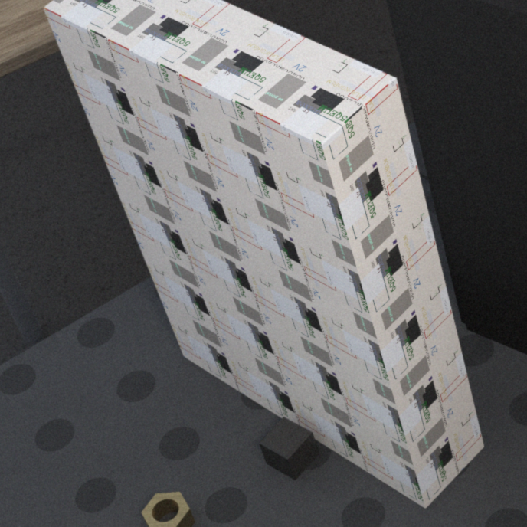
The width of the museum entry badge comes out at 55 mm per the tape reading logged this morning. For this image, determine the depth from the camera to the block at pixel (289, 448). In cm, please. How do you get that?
Physical size ~ 3.0 cm
Edges: (270, 431), (308, 465)
Size in the image = sqrt((308 - 270)**2 + (465 - 431)**2) = 51 px
Focal length ~ 1830 px
Distance = focal length * physical size / size in the image = 1830 * 3.0 / 51 = 107.6 cm
